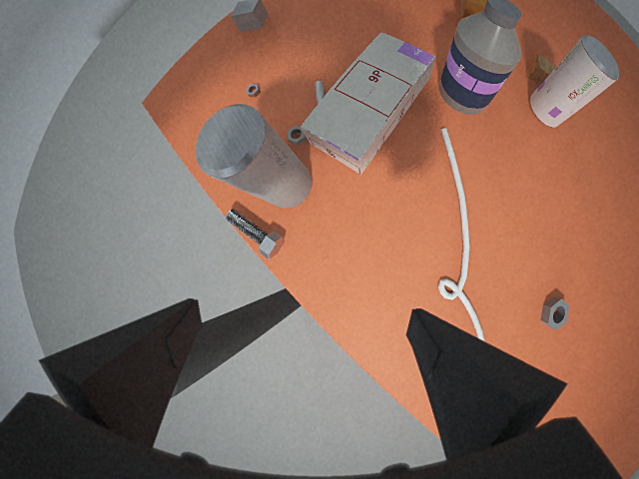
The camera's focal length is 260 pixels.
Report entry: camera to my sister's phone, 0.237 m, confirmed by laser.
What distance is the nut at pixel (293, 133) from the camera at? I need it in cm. The camera is 27.4 cm from the nut at pixel (293, 133).
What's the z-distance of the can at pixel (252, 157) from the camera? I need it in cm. I'd say 14.5 cm.
